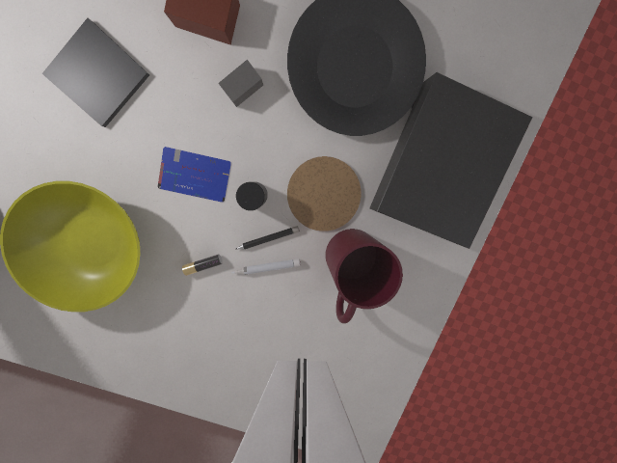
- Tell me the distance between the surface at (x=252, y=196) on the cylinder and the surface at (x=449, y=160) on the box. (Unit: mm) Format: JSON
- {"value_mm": 241}
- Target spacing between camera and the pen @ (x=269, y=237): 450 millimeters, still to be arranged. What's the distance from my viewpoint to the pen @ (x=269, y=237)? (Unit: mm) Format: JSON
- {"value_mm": 412}
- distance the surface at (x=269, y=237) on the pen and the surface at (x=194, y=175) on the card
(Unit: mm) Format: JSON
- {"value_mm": 125}
